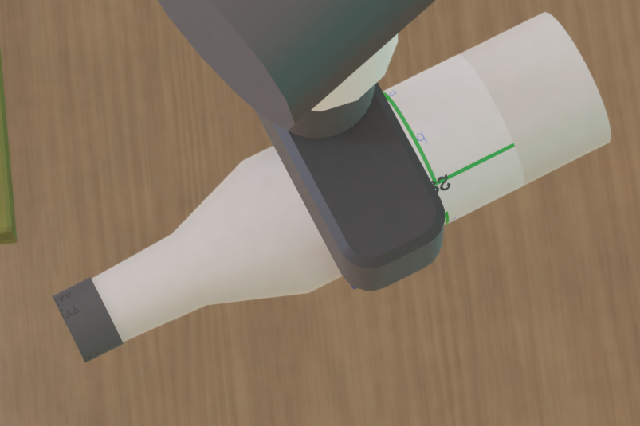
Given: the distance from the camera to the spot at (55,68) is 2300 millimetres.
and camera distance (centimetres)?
230
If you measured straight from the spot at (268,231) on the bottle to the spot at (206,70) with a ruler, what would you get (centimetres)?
123.2
